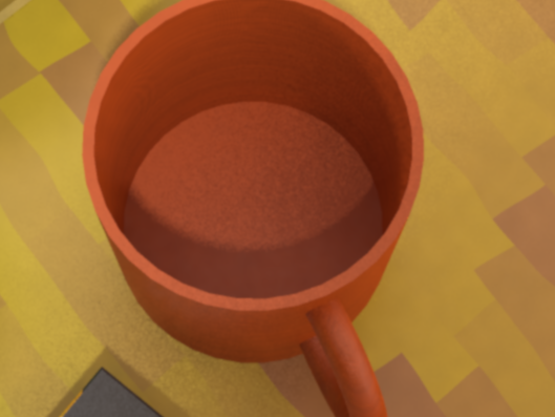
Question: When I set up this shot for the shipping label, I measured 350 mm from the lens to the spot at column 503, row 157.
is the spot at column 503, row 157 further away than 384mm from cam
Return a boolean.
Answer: false

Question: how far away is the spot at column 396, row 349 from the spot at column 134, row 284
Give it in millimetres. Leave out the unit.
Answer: 76

